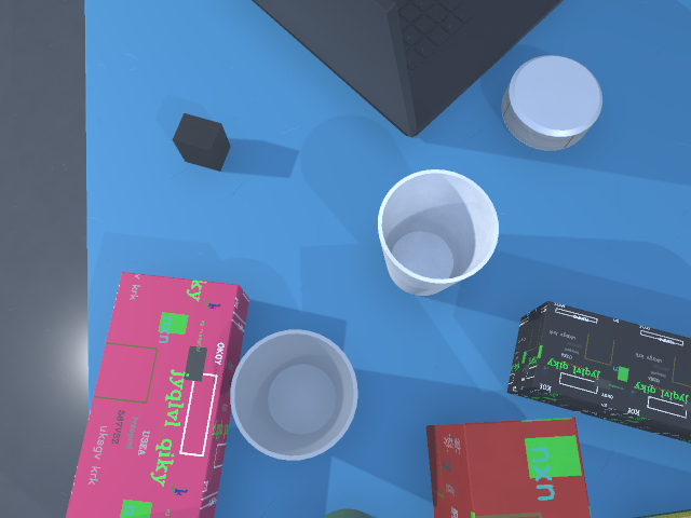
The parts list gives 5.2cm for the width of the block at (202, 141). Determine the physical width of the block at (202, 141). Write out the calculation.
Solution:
Actual size ≈ 5.2 cm (given)
There's nothing to calculate: the width is 5.2 cm.
